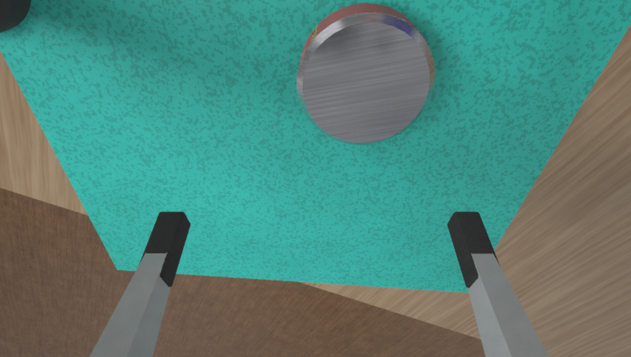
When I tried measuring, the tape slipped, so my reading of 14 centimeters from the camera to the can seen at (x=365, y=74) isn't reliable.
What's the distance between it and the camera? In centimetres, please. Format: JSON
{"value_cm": 19.4}

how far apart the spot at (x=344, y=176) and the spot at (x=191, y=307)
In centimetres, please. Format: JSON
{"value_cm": 210}

